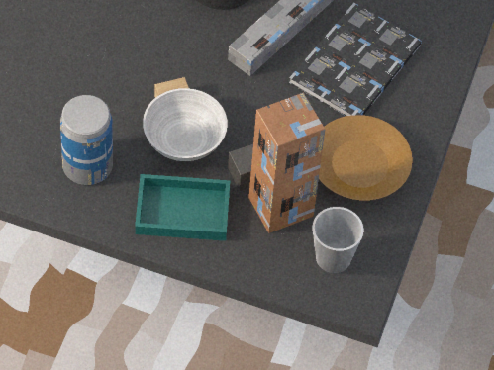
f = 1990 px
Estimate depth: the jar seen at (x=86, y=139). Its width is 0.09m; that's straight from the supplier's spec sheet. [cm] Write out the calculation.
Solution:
Actual span ~ 9.0 cm (as stated)
Endpoints: (61, 139), (112, 139)
Span in pixels = 112 - 61 = 51 px
Distance = focal length * actual span / span in pixels = 1990 * 9.0 / 51 = 351.2 cm
